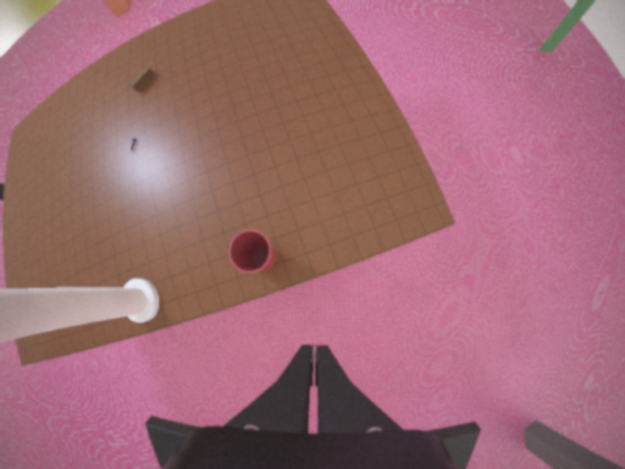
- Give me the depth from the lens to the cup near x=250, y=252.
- Roughly 0.511 meters.
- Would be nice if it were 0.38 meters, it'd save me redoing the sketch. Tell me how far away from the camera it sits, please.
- Roughly 0.511 meters.
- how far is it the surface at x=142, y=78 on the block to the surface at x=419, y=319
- Roughly 1.412 meters.
